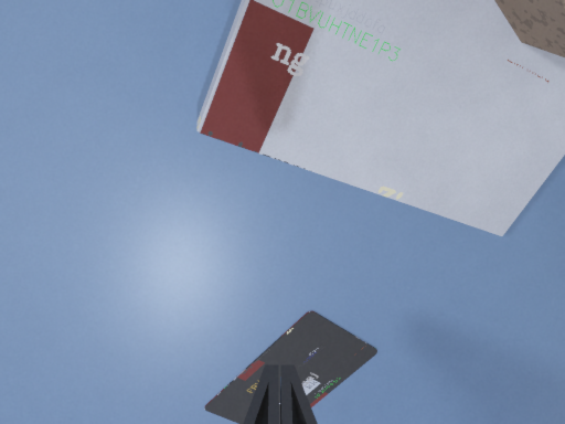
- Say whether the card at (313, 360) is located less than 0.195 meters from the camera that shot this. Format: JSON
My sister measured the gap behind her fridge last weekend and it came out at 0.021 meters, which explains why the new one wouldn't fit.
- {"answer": false}
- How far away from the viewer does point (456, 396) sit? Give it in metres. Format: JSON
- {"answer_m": 0.29}
